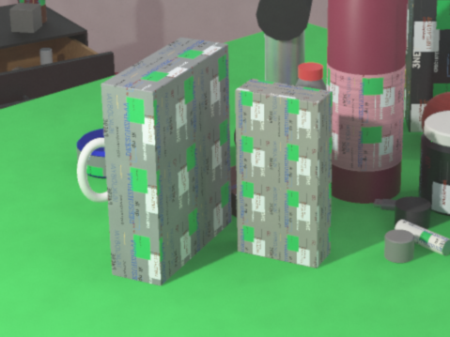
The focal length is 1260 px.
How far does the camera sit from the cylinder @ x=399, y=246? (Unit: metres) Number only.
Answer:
1.29
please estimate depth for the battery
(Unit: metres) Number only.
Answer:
1.31
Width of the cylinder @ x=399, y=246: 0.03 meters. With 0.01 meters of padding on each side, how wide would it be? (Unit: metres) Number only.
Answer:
0.05
